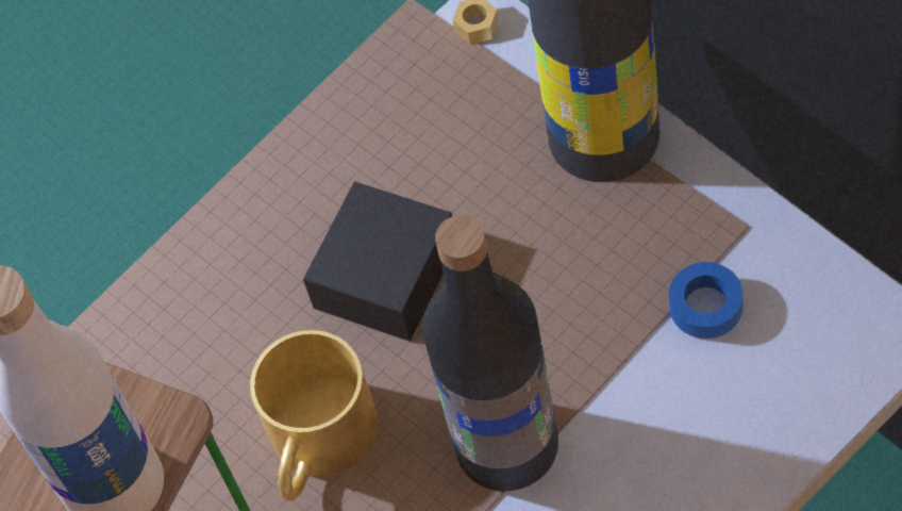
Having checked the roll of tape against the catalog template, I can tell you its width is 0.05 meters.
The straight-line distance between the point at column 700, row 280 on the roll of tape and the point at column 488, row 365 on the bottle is 0.26 meters.
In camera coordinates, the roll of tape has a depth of 1.5 meters.
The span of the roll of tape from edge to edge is 0.05 meters.
